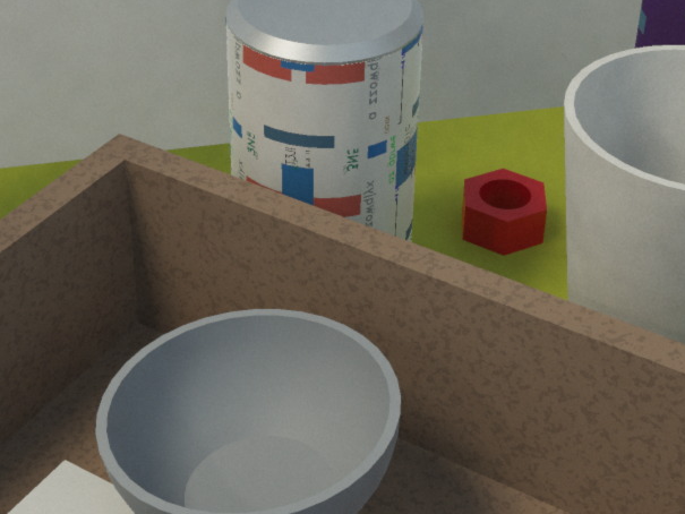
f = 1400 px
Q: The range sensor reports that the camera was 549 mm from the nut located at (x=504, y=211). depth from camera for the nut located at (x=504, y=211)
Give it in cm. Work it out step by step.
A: Depth = 54.9 cm (given)
So the depth is 54.9 cm.
